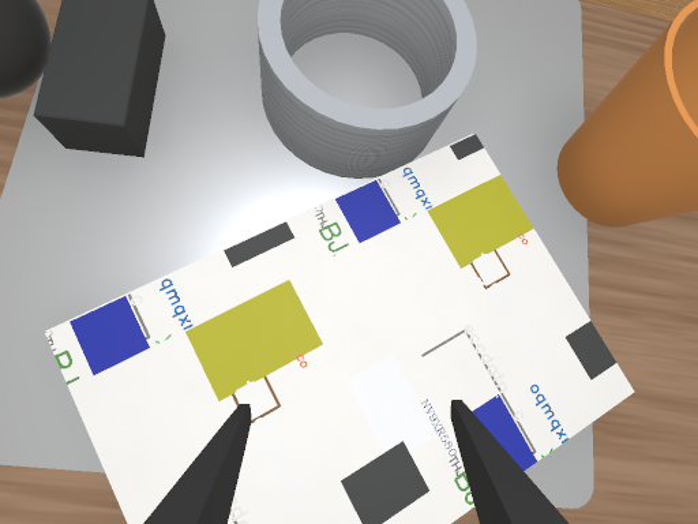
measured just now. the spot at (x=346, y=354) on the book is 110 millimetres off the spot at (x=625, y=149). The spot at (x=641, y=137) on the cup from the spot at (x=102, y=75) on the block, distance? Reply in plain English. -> The 3D distance between the spot at (x=641, y=137) on the cup and the spot at (x=102, y=75) on the block comes to 166 millimetres.
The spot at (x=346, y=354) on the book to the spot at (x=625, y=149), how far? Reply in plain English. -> The segment joining the spot at (x=346, y=354) on the book and the spot at (x=625, y=149) has a length of 110 millimetres.
